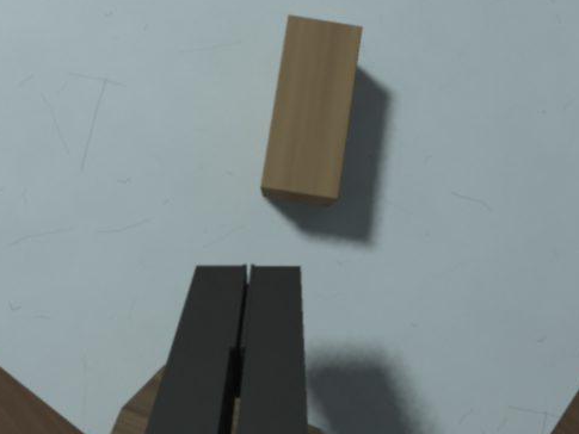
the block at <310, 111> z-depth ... 13.6 centimeters
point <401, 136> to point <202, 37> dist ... 9.3 centimeters
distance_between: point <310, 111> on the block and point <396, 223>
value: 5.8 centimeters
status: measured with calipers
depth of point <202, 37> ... 16.3 centimeters
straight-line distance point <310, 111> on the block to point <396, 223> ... 5.8 centimeters
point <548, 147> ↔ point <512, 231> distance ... 3.9 centimeters
